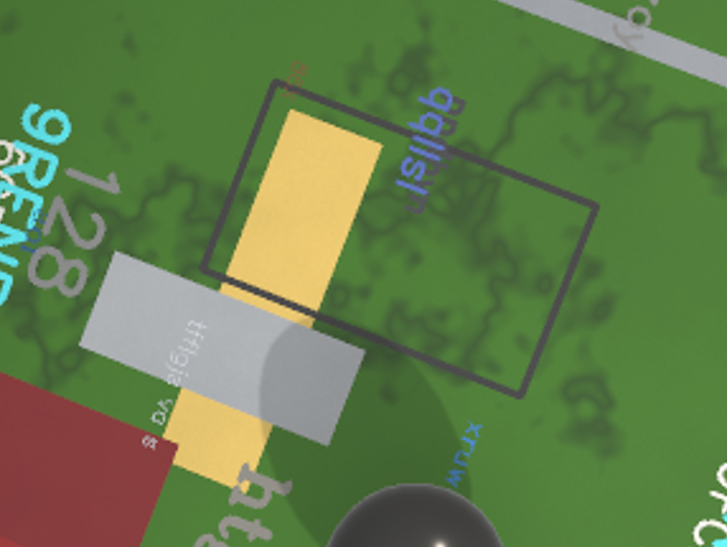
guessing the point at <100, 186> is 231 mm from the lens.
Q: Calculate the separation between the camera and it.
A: Seen from the camera, the point at <100, 186> lies at a depth of 290 mm.
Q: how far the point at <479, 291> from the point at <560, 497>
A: In the real scene, the point at <479, 291> and the point at <560, 497> are separated by 54 mm, point to point.
